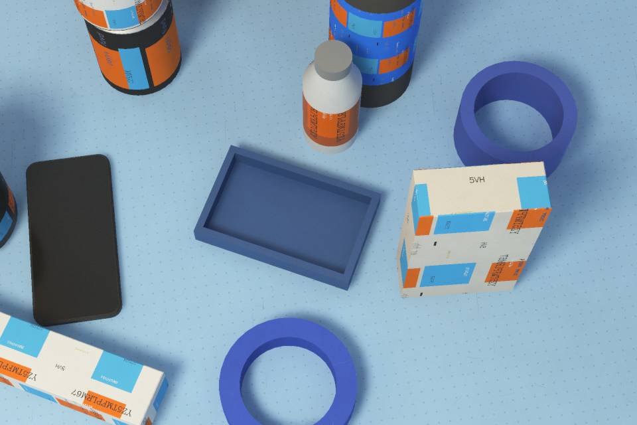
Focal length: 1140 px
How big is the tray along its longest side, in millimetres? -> 138 mm
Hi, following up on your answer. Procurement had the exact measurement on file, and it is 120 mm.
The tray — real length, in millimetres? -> 120 mm
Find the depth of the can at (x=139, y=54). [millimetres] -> 832 mm
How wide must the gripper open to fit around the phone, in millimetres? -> 63 mm
